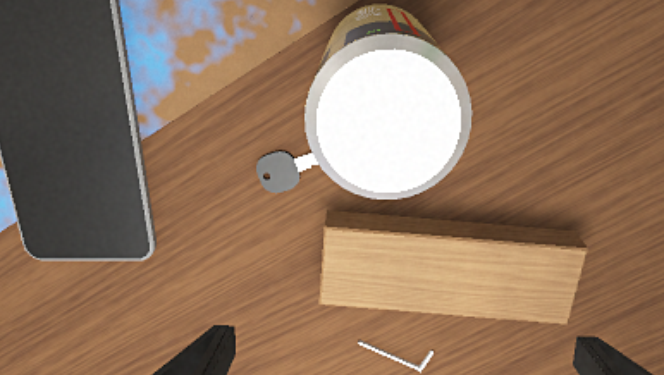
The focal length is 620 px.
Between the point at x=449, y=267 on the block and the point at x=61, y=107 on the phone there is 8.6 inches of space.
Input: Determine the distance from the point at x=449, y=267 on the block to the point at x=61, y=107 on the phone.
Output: It's 8.6 inches.
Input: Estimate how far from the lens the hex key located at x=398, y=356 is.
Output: 14.9 inches.
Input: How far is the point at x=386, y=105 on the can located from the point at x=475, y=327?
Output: 8.7 inches
